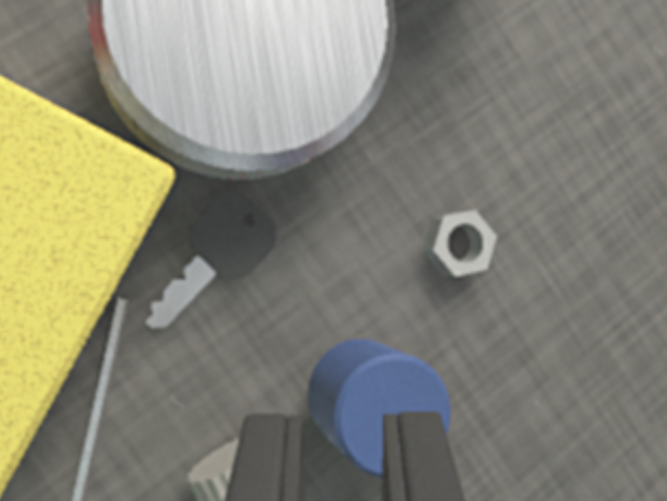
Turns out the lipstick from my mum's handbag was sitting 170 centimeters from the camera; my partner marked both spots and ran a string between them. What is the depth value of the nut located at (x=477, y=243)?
24.2 centimeters
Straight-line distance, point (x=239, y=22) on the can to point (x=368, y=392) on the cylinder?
10.5 centimeters
